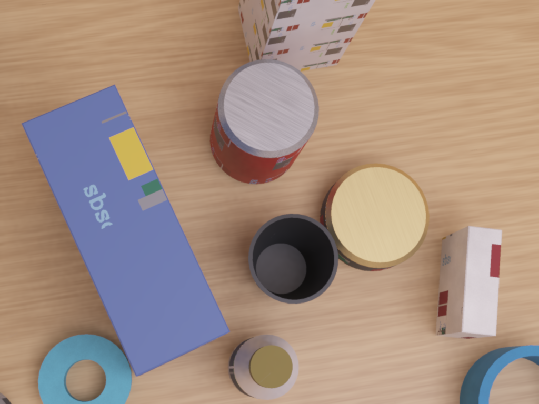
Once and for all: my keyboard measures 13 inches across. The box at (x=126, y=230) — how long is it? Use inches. 7
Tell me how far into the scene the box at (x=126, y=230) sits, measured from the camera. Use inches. 23
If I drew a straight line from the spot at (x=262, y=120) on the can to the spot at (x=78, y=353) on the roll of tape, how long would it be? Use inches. 9
